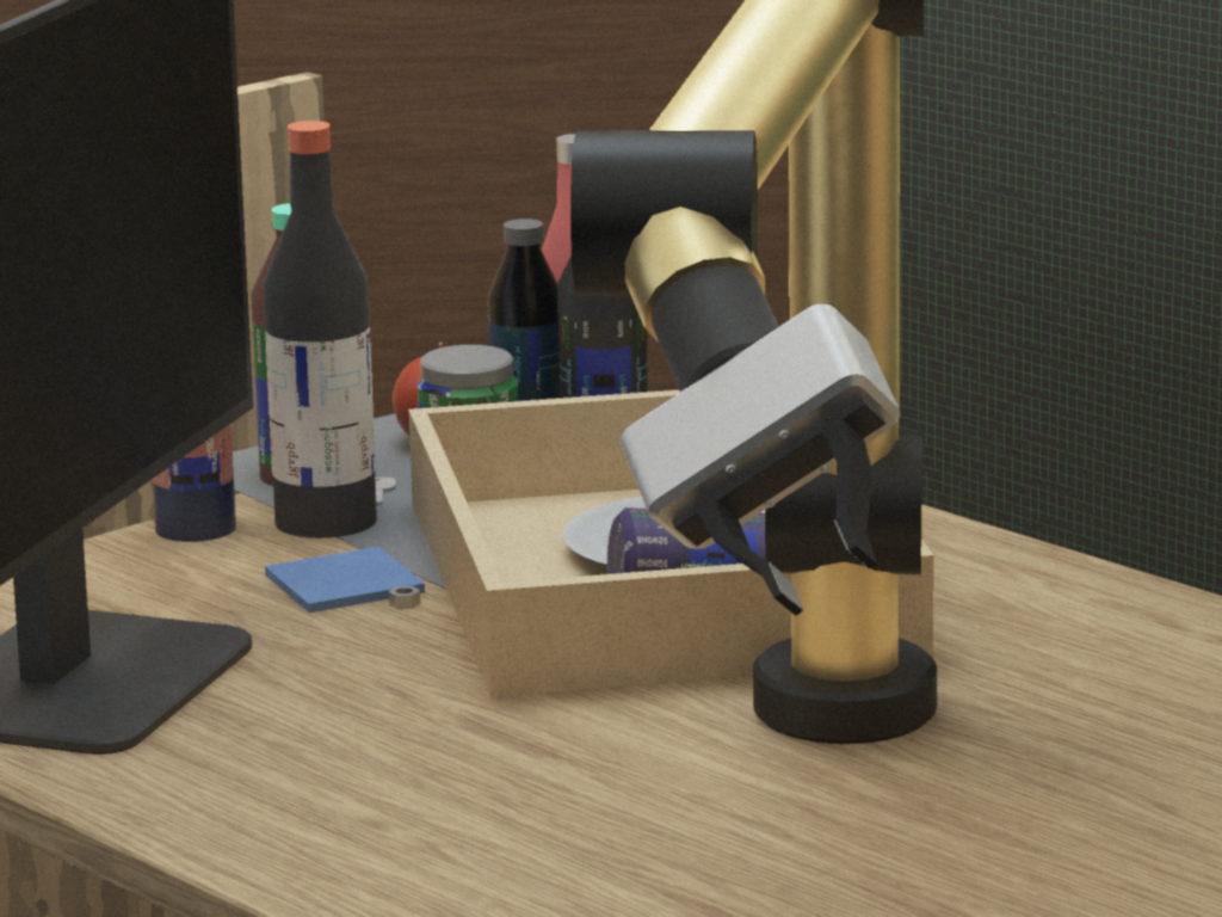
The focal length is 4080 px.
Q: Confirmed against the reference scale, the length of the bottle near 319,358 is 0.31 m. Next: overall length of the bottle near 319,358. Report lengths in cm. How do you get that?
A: True size: about 31.0 cm (your figure)
There's nothing to calculate: the length is 31.0 cm.
